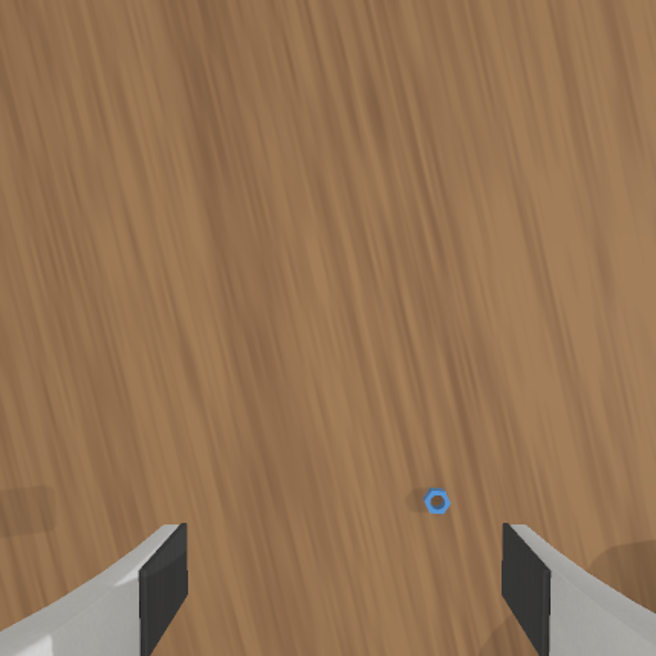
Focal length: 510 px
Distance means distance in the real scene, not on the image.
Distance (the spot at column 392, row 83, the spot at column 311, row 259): 0.08 meters
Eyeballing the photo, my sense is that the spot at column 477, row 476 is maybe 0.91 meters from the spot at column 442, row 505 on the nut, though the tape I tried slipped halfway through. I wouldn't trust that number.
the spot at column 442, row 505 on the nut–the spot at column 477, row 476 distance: 0.02 meters
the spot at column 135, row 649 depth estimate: 0.09 meters
